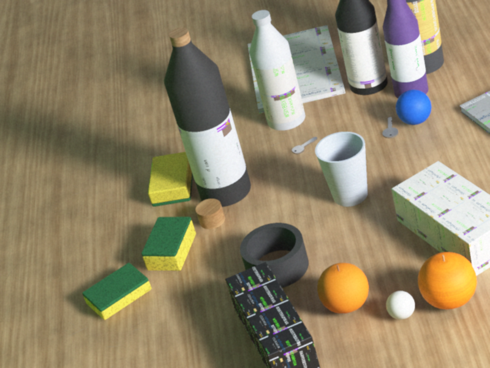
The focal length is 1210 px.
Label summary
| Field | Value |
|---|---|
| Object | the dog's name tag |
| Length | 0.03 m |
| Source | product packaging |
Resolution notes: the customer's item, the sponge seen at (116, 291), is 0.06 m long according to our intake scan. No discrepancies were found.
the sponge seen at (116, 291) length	0.06 m
